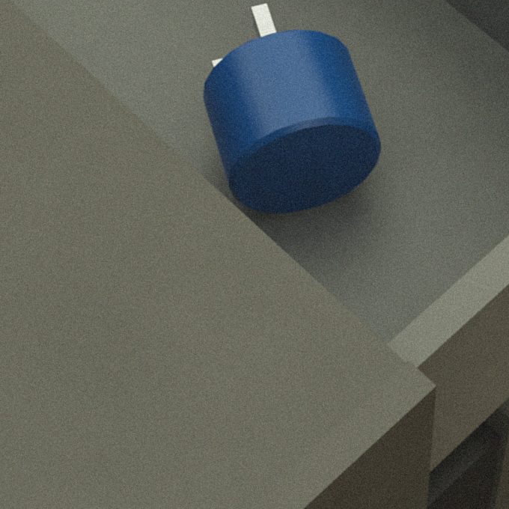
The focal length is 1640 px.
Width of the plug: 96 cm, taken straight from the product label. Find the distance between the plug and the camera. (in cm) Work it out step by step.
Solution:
96 cm can't be right, so I'll go by the picture.
Physical size ~ 3.9 cm
Edges: (212, 128), (360, 84)
Apparent size = sqrt((360 - 212)**2 + (128 - 84)**2) = 154 px
Distance from the camera = focal length * physical size / apparent size = 1640 * 3.9 / 154 = 41.5 cm
